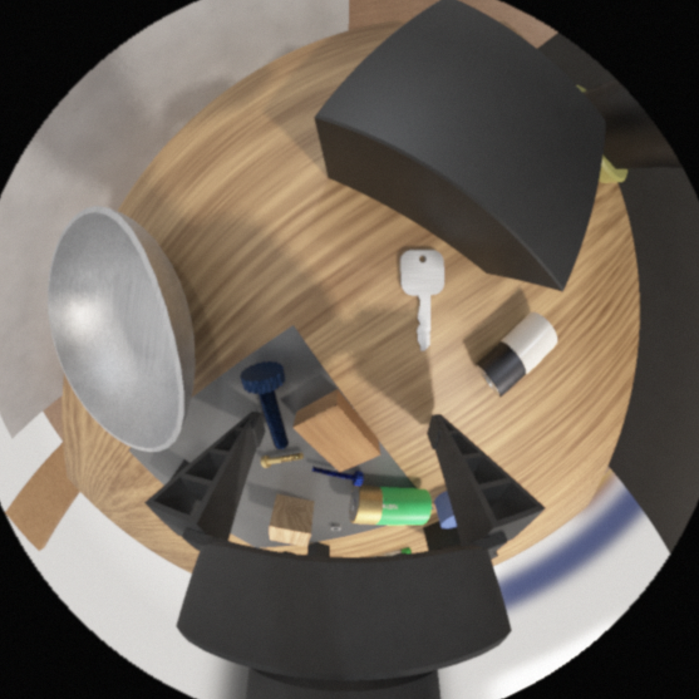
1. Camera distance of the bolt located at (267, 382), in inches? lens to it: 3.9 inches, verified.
3.9 inches
